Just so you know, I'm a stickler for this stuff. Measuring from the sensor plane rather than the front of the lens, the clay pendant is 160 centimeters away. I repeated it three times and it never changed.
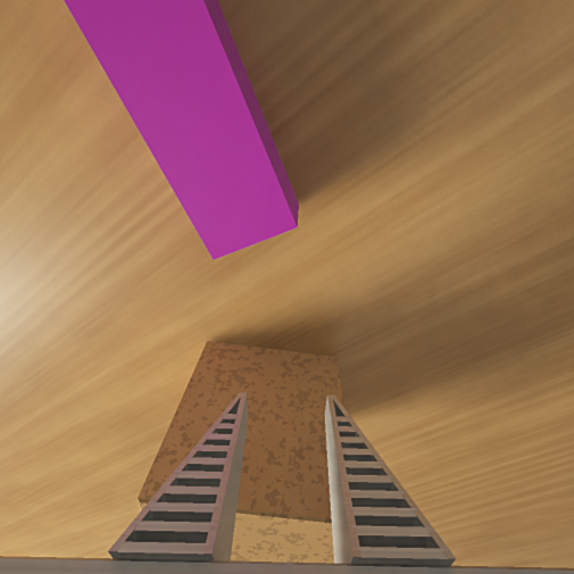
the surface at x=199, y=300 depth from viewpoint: 15.2 centimeters
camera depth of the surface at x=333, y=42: 10 centimeters
